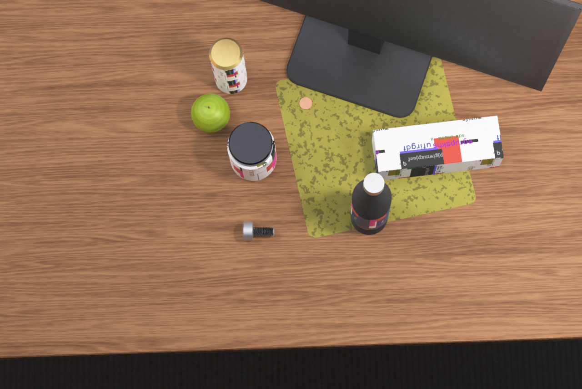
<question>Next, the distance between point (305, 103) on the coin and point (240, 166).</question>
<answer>roughly 0.6 feet</answer>
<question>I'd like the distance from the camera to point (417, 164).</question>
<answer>It's 7.3 feet away.</answer>
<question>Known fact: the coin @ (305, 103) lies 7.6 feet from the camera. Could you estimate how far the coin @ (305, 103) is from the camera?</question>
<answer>7.6 feet from the camera.</answer>
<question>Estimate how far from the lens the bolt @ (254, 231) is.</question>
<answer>The camera is 7.4 feet from the bolt @ (254, 231).</answer>
